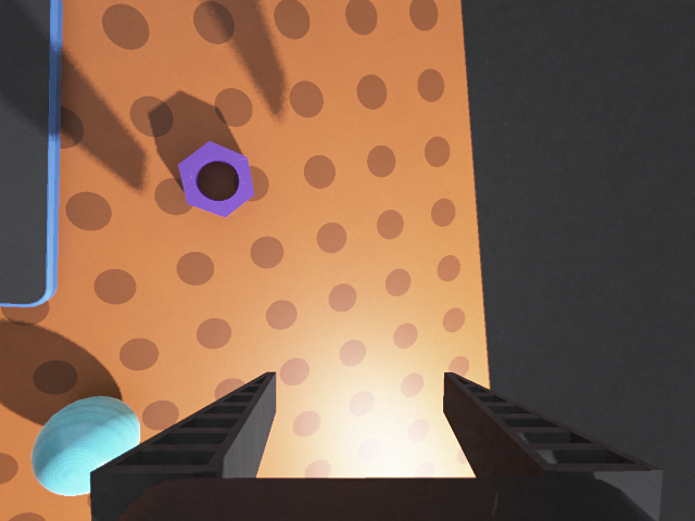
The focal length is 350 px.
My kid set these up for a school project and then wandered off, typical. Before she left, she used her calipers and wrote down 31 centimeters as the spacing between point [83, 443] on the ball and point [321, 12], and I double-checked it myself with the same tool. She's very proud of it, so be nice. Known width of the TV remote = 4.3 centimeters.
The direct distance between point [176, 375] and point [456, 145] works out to 29 centimeters.
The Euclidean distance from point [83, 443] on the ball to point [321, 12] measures 31 centimeters.
